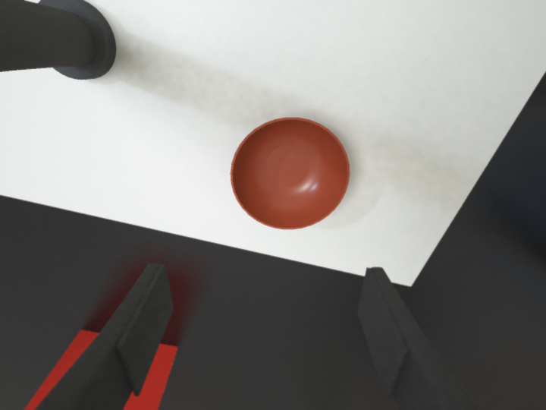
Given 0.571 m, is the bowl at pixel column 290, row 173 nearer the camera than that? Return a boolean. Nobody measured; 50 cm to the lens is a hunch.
true
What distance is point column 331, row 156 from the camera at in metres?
approximately 0.406 m
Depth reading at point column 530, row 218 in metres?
approximately 1.37 m
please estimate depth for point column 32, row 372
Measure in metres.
approximately 1.839 m
